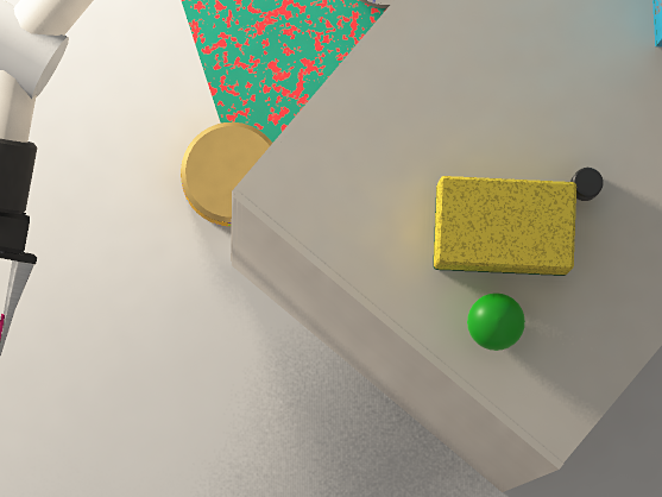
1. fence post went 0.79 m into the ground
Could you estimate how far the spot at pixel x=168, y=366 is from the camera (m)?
2.54 m
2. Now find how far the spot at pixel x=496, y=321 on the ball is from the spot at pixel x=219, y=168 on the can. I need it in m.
0.51 m
